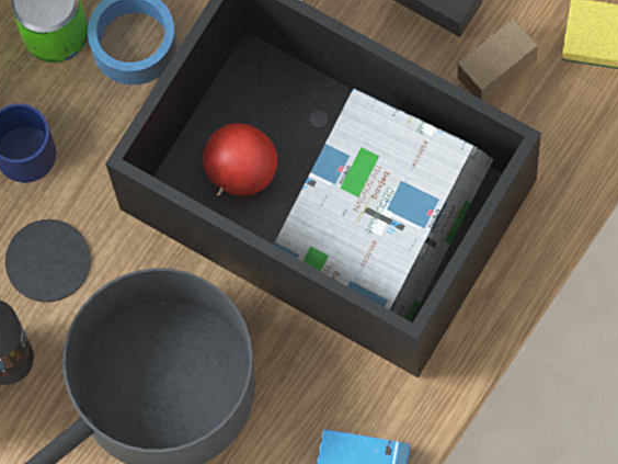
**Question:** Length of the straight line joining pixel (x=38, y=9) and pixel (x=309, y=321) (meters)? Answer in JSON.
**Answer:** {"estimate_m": 0.45}

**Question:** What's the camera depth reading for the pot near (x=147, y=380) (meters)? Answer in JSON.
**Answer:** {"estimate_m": 3.65}

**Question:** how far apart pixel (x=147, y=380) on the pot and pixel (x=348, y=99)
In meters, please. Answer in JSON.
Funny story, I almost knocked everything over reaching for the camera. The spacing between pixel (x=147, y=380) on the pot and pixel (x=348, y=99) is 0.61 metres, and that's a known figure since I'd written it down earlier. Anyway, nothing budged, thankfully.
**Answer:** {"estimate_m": 0.61}

